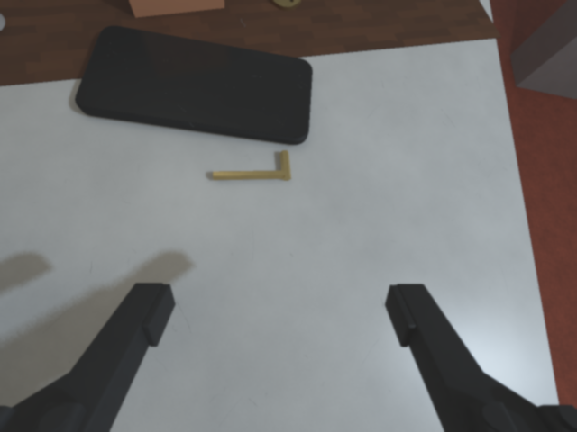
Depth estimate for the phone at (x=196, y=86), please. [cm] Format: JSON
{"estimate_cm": 19.7}
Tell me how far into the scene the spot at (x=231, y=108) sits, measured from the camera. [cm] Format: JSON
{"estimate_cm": 19.5}
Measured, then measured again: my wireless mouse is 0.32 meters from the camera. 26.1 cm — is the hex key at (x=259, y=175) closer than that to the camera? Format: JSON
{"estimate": true}
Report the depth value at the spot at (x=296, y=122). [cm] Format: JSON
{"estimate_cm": 19.9}
